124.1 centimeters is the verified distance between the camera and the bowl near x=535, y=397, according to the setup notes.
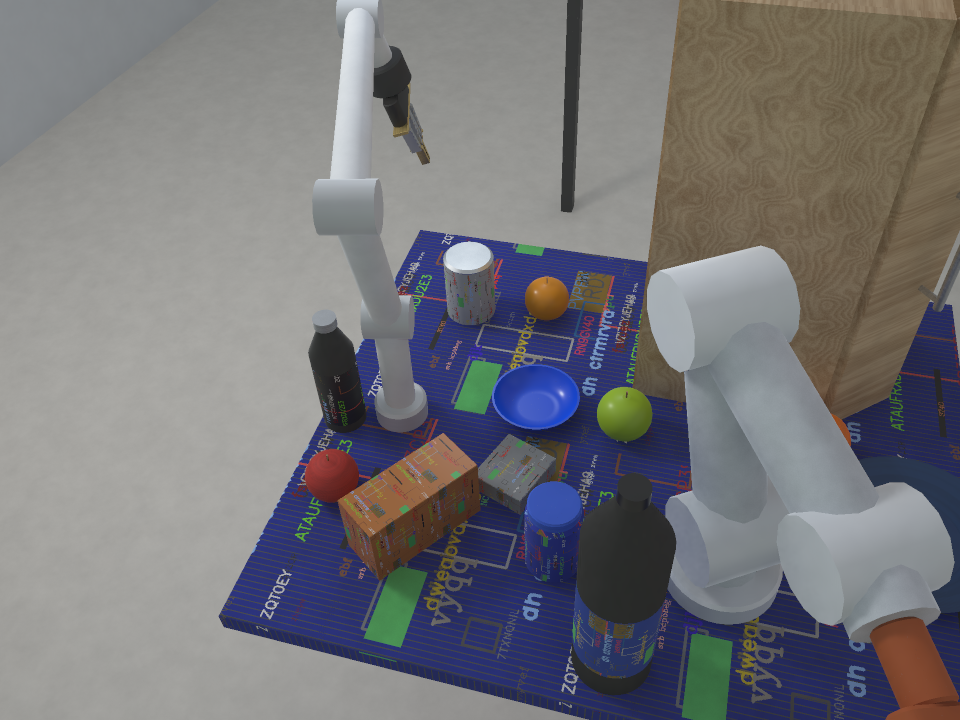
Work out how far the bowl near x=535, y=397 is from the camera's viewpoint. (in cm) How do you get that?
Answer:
Depth = 124.1 cm (as stated)
There's nothing to calculate: the depth is 124.1 cm.
